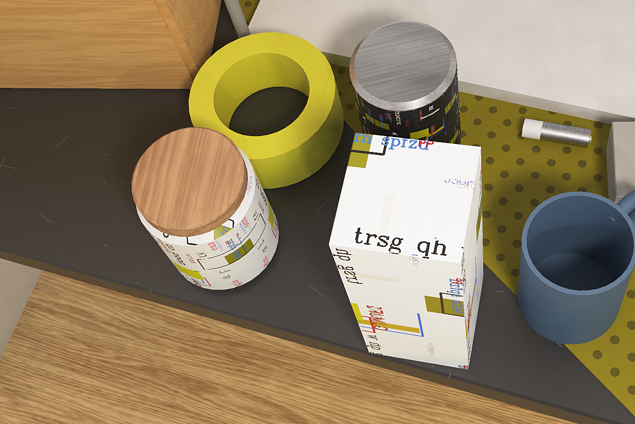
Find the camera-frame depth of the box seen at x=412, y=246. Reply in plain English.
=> 19.8 inches, roughly.
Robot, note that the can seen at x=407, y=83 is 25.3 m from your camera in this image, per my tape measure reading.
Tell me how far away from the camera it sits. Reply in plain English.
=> About 25.3 inches, going by the photo. Is 25.3 m a typo?
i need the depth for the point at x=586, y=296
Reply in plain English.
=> About 22.7 inches from the camera.
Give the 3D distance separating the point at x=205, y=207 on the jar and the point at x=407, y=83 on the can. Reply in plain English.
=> Somewhere around 6.3 inches.
